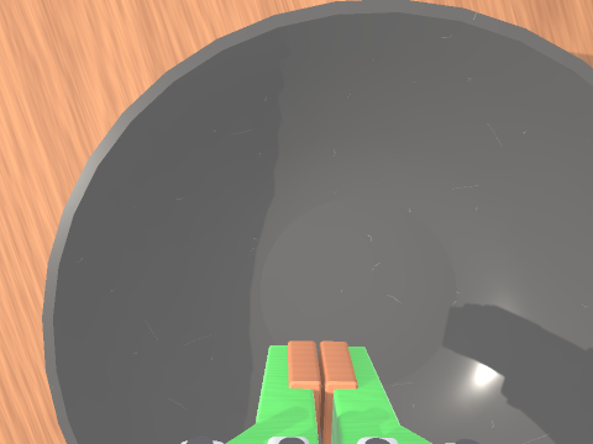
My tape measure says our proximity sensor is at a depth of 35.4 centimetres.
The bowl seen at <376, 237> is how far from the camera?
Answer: 18.4 centimetres.
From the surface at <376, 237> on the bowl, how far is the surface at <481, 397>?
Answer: 6.5 centimetres.
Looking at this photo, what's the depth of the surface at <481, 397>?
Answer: 17.9 centimetres.
